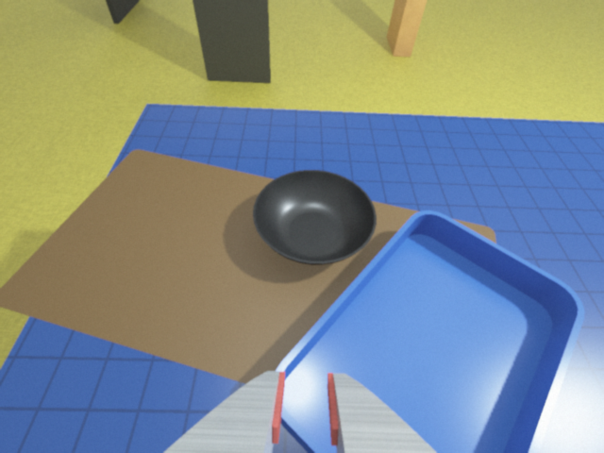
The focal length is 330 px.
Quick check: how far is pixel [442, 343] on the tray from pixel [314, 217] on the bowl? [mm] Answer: around 229 millimetres
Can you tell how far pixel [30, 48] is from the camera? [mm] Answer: around 2046 millimetres
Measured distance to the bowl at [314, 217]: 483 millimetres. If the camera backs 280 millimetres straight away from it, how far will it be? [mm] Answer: 763 millimetres
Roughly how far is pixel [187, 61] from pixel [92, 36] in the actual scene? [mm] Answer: around 754 millimetres
